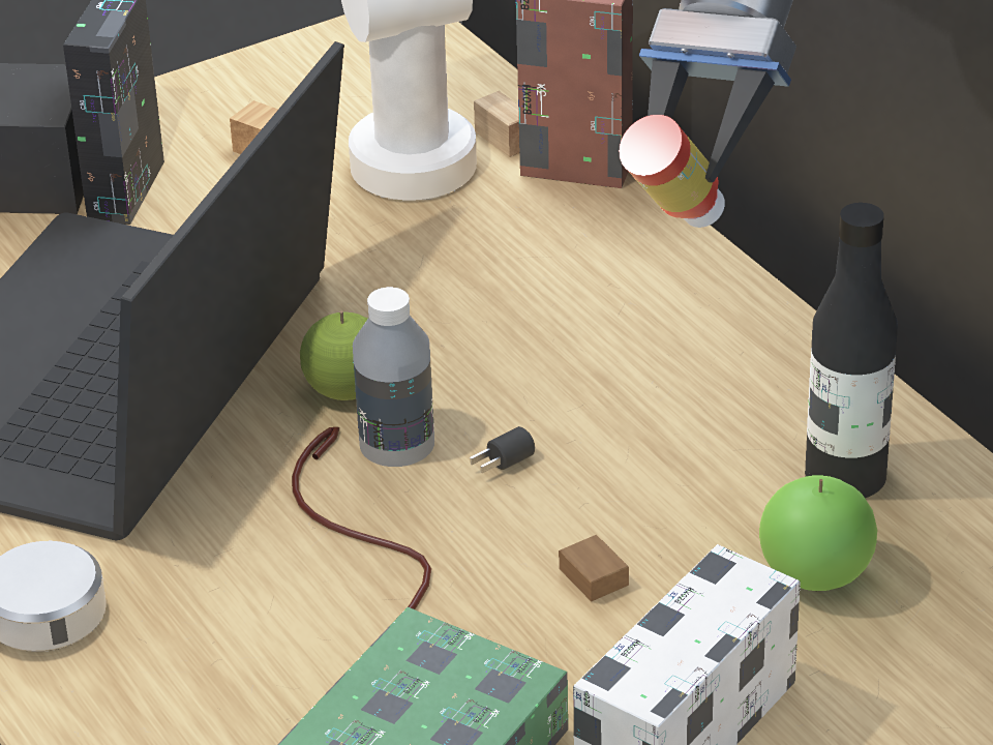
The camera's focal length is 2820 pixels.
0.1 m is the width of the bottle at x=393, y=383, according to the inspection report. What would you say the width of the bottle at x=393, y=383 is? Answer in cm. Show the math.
Real size ≈ 10.0 cm (from the question)
No estimate is needed, so the answer is 10.0 cm.
